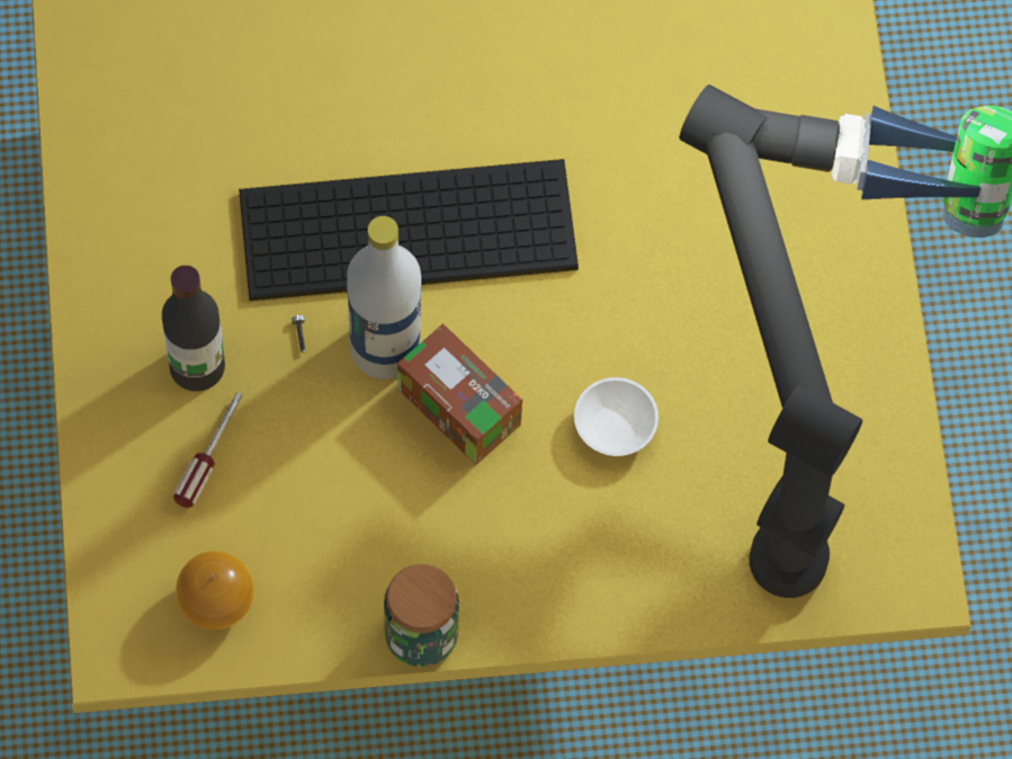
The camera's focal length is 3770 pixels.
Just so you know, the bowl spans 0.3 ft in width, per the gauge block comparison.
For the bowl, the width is 0.3 ft.
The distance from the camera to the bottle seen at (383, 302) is 13.6 ft.
